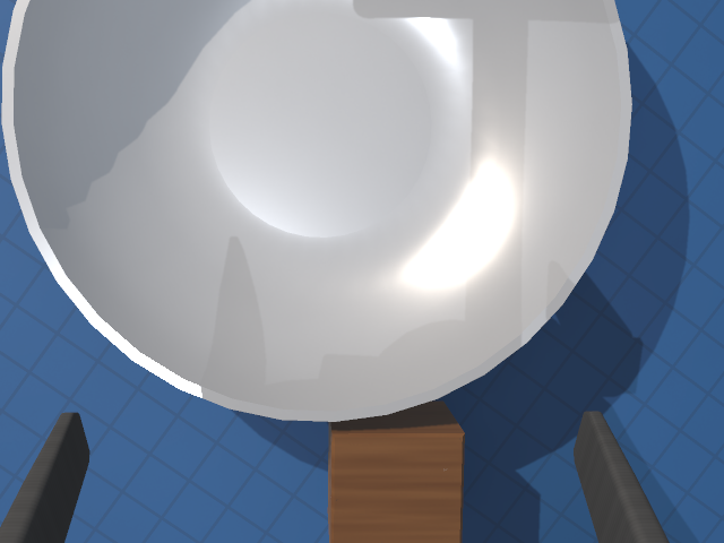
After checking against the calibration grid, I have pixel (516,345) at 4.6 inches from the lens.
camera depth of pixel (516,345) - 4.6 inches
